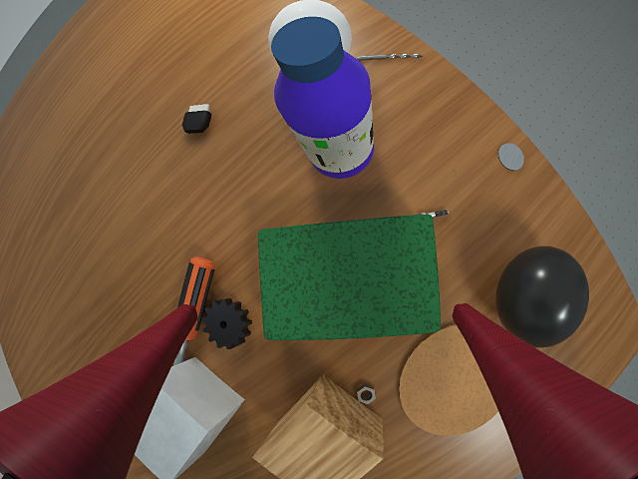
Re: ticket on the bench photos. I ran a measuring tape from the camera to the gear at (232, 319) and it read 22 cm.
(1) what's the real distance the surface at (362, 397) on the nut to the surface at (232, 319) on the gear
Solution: 11.3 cm
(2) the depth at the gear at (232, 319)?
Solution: 22 cm, as you mentioned.
